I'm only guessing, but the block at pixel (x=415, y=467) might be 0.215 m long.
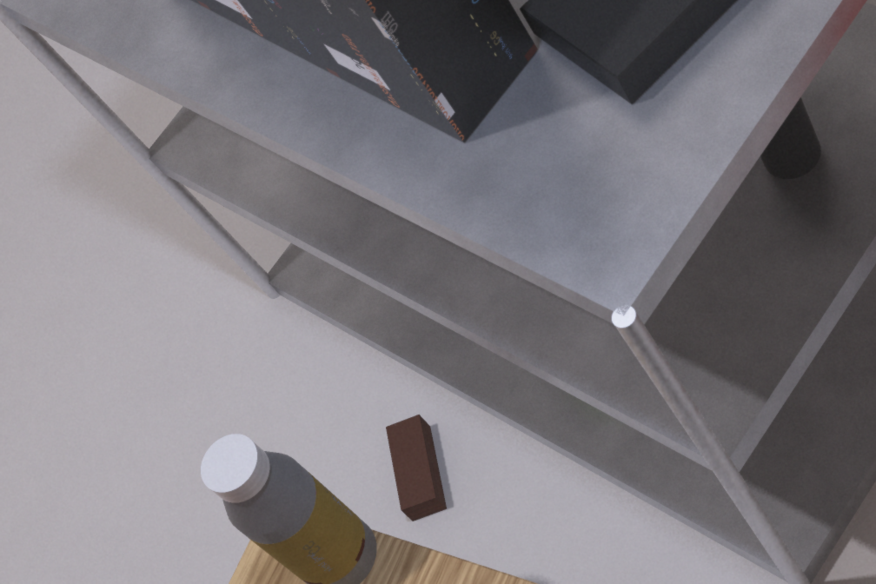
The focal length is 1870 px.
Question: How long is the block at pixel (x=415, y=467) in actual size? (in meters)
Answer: 0.062

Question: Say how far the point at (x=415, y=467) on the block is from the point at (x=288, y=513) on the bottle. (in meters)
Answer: 0.22

